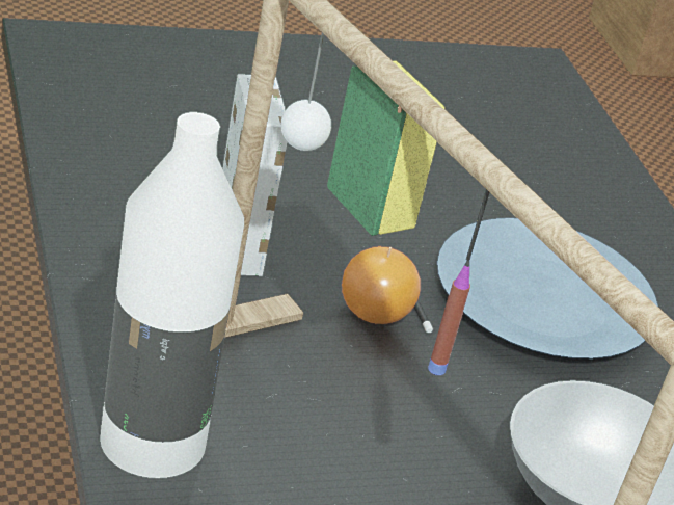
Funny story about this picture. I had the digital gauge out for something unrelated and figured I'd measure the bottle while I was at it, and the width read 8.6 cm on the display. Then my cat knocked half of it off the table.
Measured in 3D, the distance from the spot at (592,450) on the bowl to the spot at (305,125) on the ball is 41.1 cm.
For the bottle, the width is 8.6 cm.
